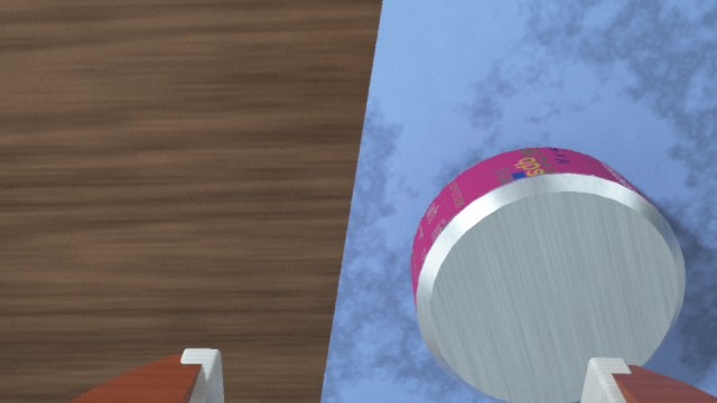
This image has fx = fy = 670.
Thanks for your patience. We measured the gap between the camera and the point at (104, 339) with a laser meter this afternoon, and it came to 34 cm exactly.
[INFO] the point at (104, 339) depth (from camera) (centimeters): 34
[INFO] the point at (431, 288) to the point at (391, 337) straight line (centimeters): 7.2
